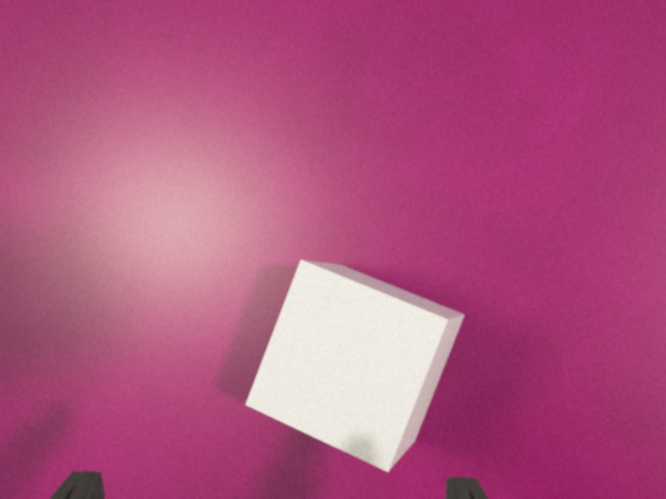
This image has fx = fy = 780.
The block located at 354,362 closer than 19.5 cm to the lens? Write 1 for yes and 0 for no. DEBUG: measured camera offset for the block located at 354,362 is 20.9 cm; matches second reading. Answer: 0
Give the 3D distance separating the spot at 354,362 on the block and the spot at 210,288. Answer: 7.7 cm
